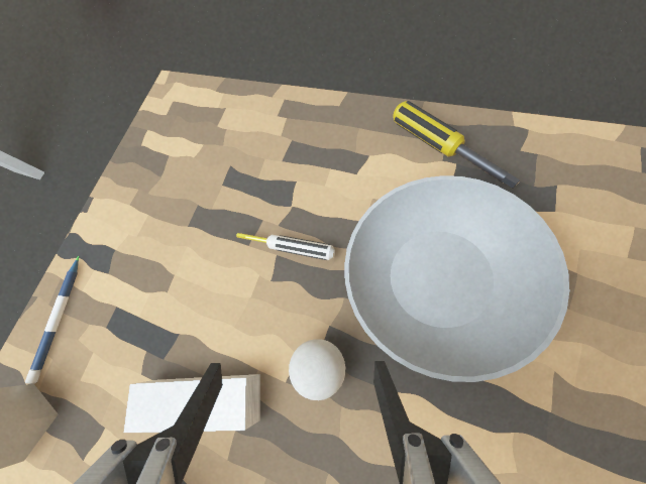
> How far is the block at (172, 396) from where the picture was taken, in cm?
22 cm
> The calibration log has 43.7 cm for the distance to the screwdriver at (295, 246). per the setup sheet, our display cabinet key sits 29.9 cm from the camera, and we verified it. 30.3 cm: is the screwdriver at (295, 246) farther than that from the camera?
yes
